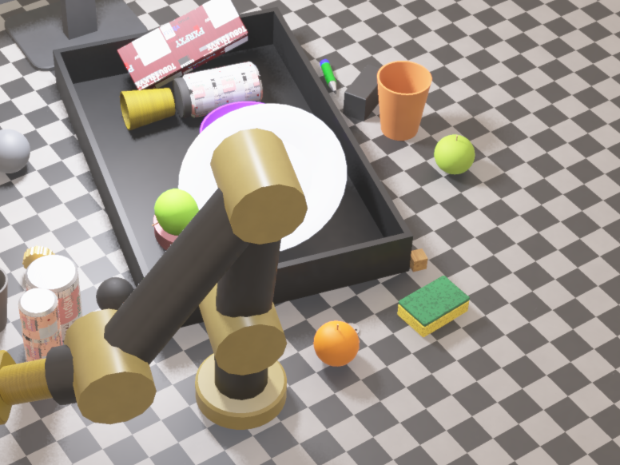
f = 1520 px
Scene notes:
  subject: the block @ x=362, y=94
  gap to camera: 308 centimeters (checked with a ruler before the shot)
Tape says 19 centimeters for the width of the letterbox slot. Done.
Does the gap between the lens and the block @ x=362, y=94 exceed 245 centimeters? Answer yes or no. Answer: yes
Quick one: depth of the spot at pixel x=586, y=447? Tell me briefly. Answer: The camera is 253 centimeters from the spot at pixel x=586, y=447.
